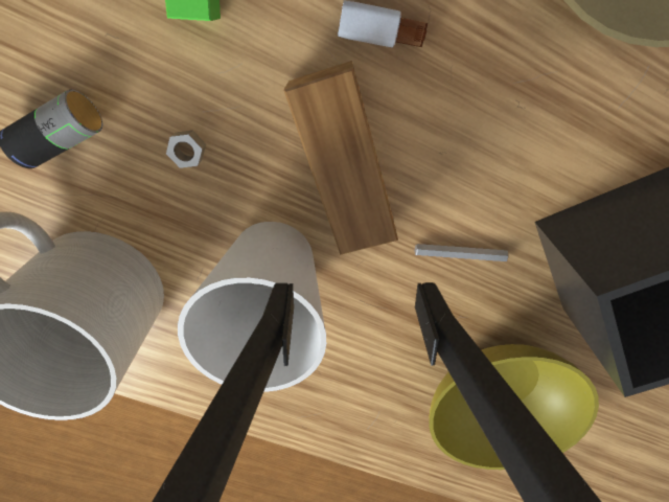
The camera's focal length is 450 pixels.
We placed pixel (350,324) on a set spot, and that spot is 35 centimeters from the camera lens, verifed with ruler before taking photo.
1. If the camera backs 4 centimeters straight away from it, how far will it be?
39 centimeters
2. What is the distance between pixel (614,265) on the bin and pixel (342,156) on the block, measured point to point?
Roughly 16 centimeters
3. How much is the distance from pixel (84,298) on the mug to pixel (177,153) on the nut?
Roughly 10 centimeters
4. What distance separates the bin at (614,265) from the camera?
Roughly 24 centimeters
